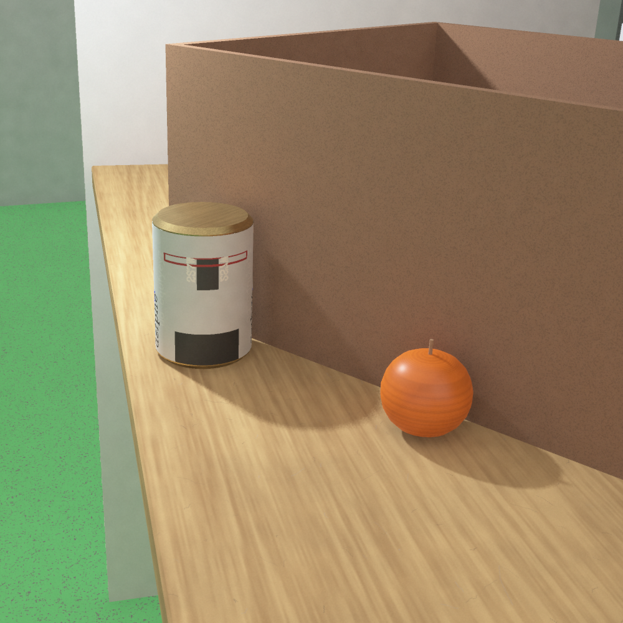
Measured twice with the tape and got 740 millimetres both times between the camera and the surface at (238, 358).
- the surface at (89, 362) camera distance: 2544 millimetres
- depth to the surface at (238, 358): 740 millimetres
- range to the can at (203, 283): 698 millimetres
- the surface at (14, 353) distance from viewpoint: 2580 millimetres
